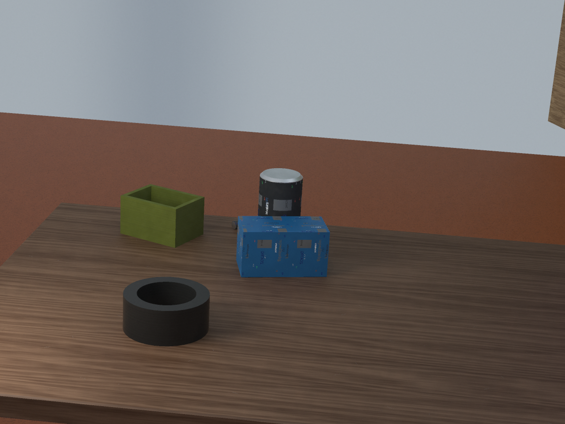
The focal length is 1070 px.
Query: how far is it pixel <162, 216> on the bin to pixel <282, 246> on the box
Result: about 0.22 m
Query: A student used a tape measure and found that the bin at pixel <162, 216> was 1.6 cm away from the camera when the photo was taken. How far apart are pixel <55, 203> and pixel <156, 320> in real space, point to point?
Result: about 3.53 m
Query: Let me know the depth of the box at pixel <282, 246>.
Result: about 1.55 m
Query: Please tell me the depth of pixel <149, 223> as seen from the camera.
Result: about 1.67 m
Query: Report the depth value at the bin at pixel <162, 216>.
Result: Roughly 1.65 m. The 1.6 cm figure must have the wrong number or unit.
